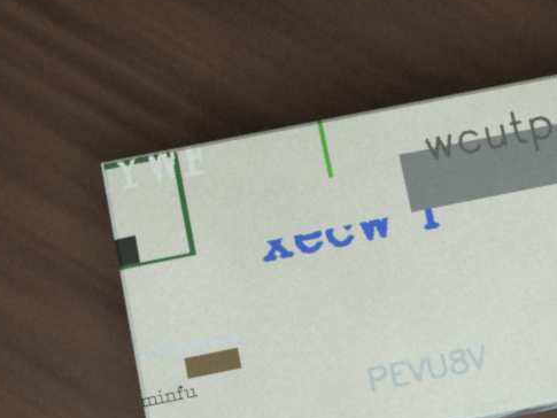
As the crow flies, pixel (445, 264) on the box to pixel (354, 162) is 2.5 cm.
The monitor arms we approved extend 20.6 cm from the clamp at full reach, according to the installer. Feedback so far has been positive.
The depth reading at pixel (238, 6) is 33.5 cm.
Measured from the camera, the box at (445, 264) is 24.1 cm away.
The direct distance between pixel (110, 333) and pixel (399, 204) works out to 10.2 cm.
